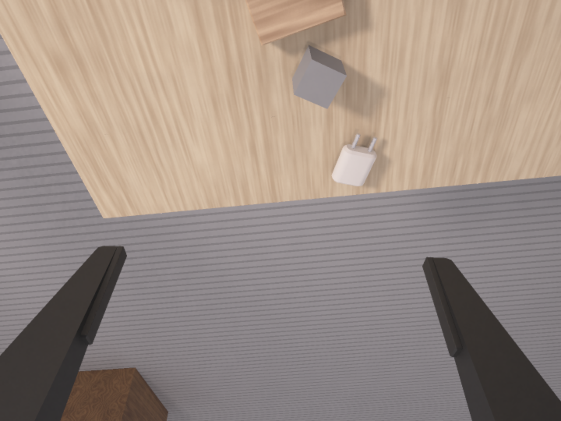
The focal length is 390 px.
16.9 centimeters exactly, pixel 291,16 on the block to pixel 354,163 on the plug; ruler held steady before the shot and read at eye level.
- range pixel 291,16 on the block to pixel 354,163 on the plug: 16.9 centimeters
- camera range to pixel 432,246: 161.5 centimeters
